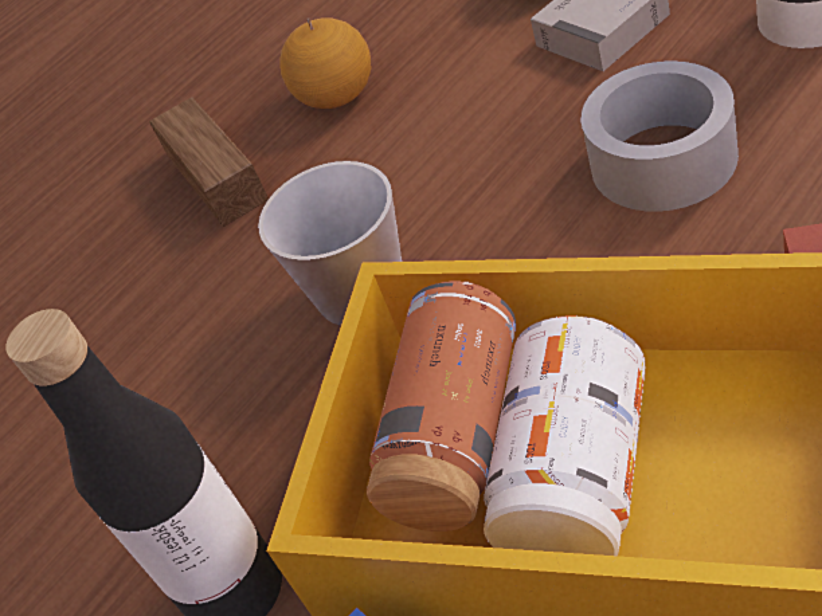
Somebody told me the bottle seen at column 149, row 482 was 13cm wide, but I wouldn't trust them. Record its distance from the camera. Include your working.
Physical span ~ 5.8 cm
Opposite edges: (94, 511), (188, 431)
Span in pixels = sqrt((188 - 94)**2 + (511 - 431)**2) = 123 px
Focal length ~ 1140 px
Distance from the camera = focal length * physical span / span in pixels = 1140 * 5.8 / 123 = 53.8 cm
